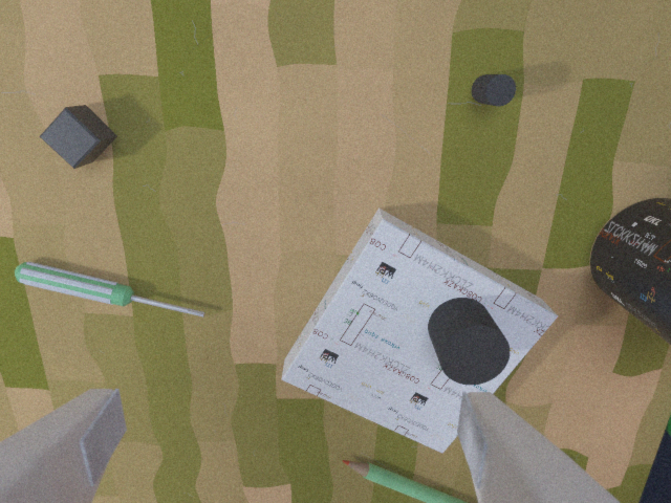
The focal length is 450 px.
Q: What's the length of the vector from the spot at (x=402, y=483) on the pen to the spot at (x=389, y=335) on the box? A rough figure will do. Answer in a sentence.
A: A string stretched from the spot at (x=402, y=483) on the pen to the spot at (x=389, y=335) on the box would measure 13 centimetres.
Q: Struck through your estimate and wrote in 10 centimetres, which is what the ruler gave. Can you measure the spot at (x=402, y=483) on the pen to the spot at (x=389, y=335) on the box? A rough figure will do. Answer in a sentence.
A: The straight-line distance between the spot at (x=402, y=483) on the pen and the spot at (x=389, y=335) on the box is 10 centimetres.
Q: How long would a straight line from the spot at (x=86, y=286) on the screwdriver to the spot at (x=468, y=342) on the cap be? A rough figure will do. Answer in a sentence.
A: As the crow flies, the spot at (x=86, y=286) on the screwdriver to the spot at (x=468, y=342) on the cap is 16 centimetres.
